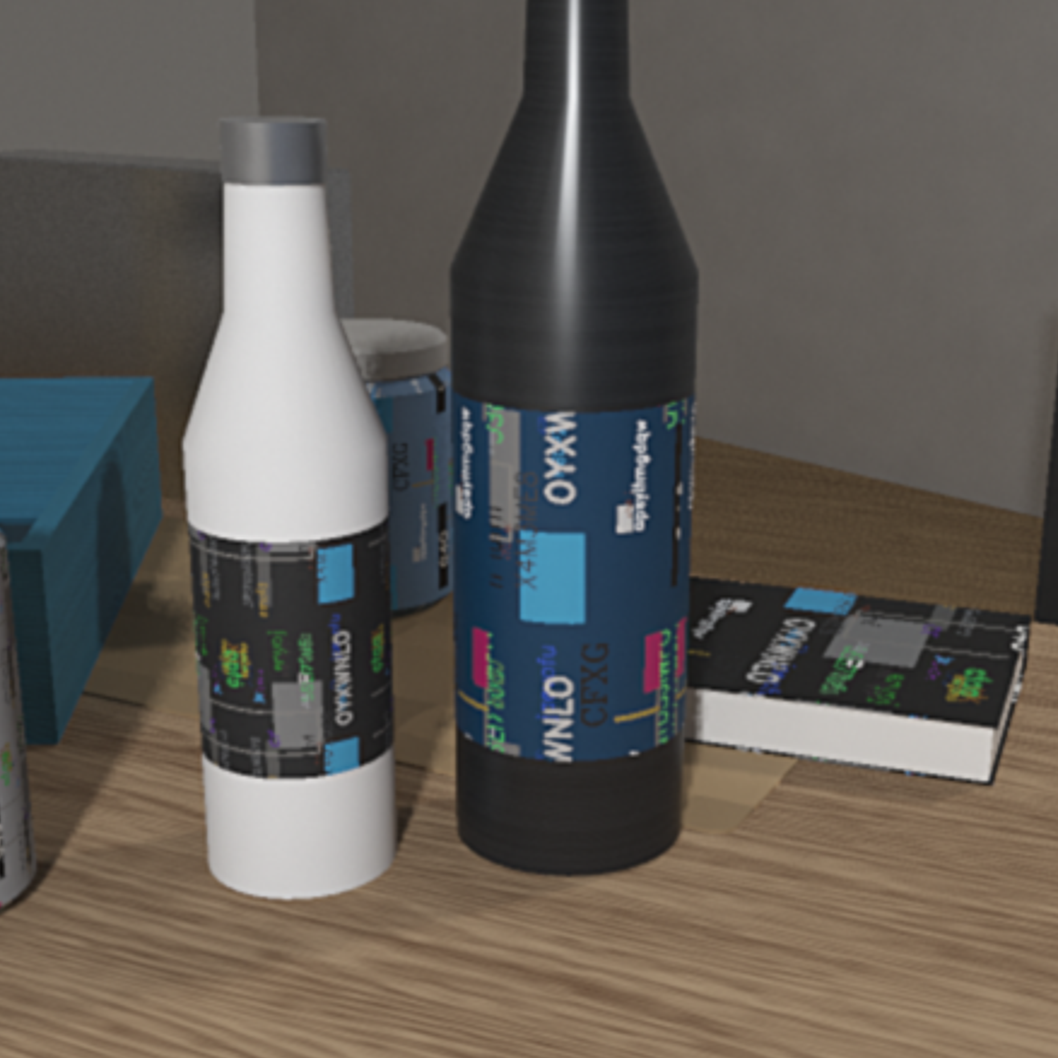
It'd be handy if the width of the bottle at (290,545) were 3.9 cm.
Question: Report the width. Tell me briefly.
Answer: 5.7 cm, roughly.

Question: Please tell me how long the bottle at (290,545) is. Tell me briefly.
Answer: Probably 23.3 cm.

